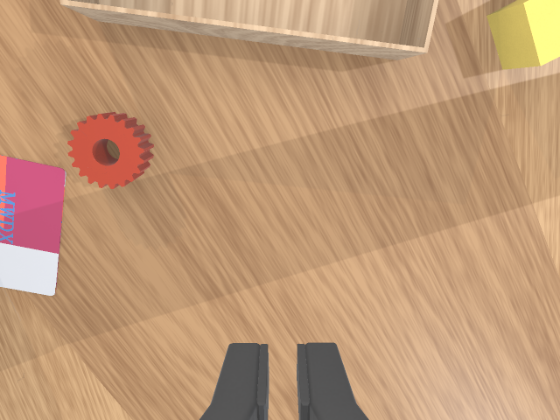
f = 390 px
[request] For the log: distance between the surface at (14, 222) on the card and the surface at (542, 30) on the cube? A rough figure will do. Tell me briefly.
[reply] Around 12 inches.
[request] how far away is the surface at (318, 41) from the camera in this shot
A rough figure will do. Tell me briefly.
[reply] Roughly 7 inches from the viewpoint.
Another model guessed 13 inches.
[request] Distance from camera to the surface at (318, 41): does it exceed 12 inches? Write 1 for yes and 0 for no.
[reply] 0
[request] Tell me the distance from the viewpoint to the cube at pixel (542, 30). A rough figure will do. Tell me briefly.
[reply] Roughly 7 inches from the viewpoint.
